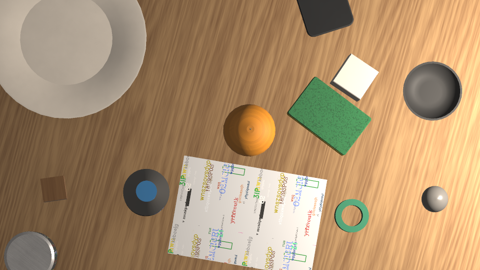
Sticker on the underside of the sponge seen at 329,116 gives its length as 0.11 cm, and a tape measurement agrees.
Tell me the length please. That 0.11 cm doesn't fit this picture. I'd estimate 0.11 metres.
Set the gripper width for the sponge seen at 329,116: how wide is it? 0.07 metres
